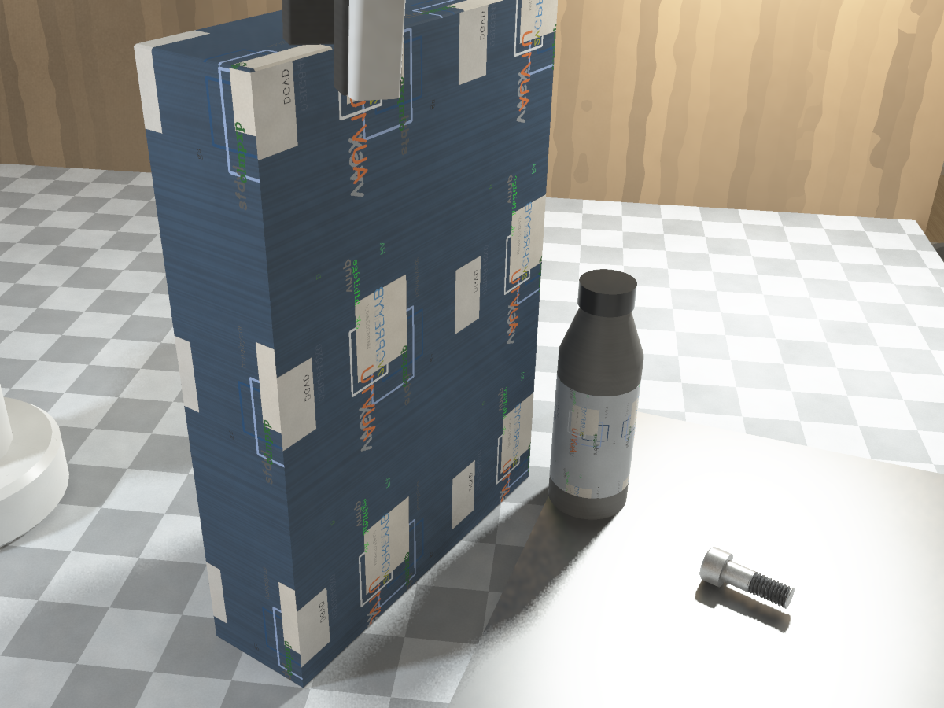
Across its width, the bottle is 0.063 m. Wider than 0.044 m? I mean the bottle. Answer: Yes.
